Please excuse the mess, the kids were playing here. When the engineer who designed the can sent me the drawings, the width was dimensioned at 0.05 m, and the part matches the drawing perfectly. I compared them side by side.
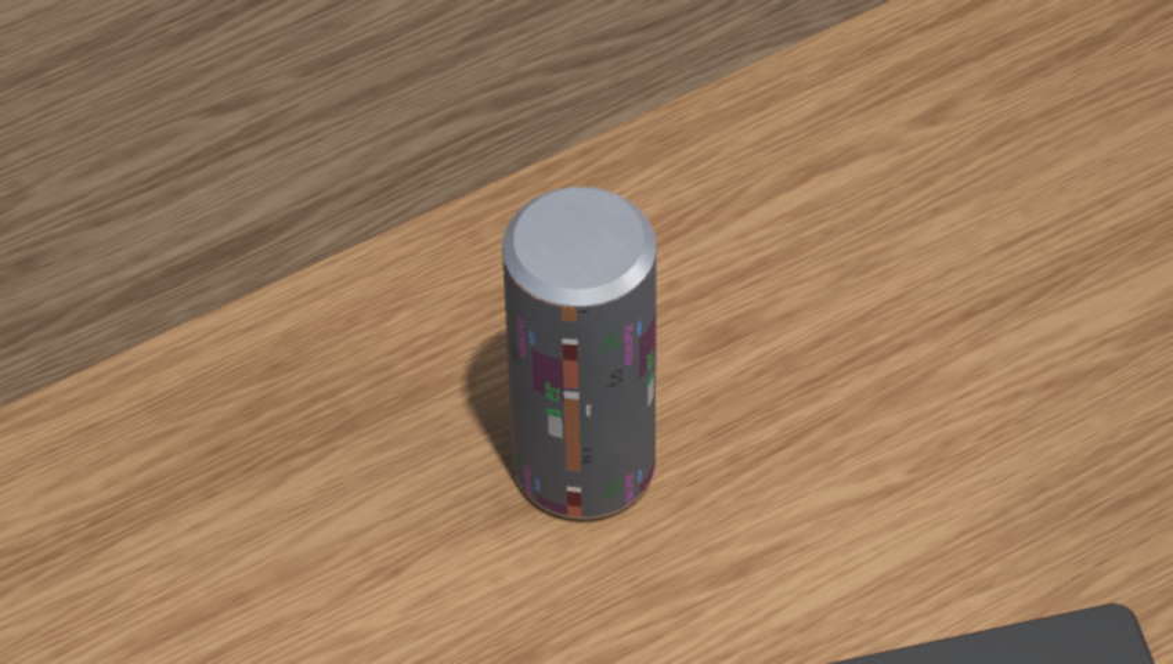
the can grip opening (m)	0.05
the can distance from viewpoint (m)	1.23
